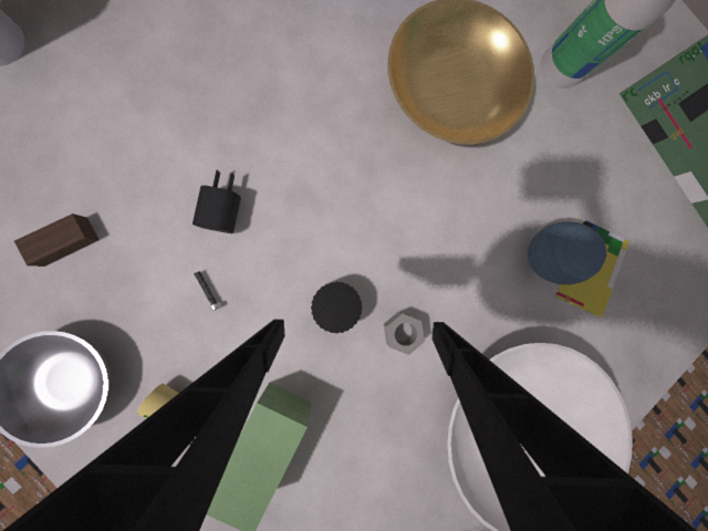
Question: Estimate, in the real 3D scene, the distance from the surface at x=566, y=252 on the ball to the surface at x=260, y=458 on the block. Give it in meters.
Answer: ~0.29 m

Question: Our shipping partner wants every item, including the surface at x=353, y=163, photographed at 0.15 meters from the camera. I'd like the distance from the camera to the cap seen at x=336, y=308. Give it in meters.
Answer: ~0.24 m

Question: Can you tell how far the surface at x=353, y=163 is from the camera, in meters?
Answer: ~0.273 m

